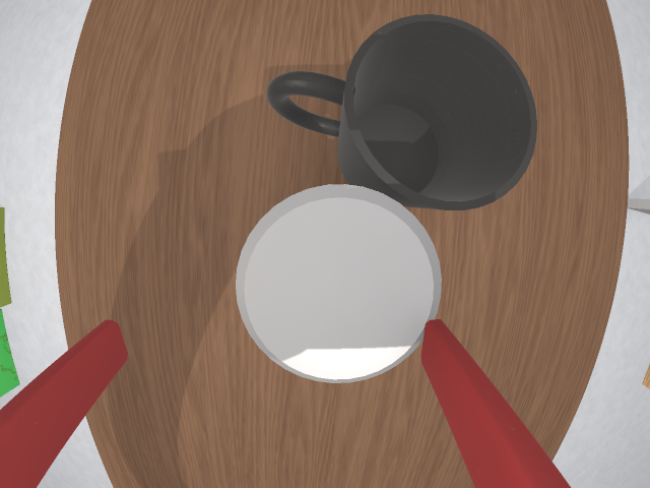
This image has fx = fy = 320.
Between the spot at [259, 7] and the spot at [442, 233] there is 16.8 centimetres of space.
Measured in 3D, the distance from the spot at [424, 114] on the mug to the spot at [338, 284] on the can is 11.7 centimetres.
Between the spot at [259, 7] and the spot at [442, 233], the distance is 16.8 centimetres.
